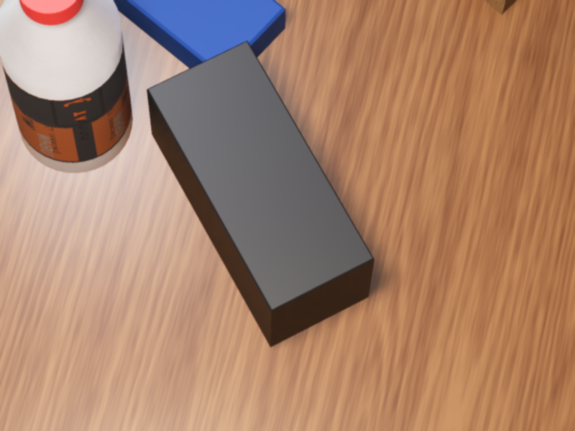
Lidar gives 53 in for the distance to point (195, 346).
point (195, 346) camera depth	53 in.
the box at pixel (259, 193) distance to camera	51.3 in.
